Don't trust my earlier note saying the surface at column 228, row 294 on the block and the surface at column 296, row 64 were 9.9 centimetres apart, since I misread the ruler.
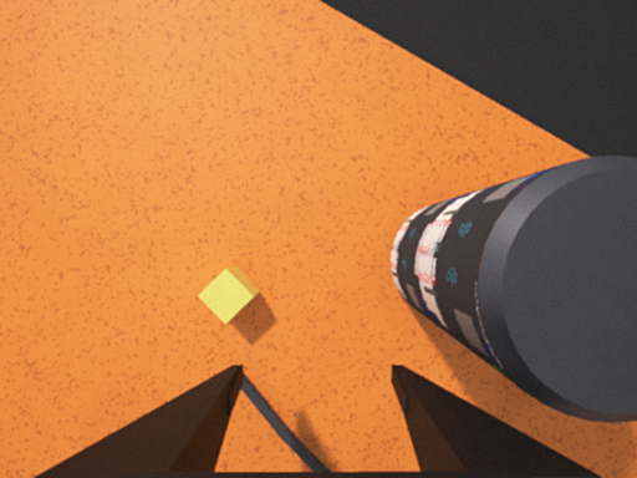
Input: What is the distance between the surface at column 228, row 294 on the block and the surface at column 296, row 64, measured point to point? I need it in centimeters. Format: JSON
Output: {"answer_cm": 13.4}
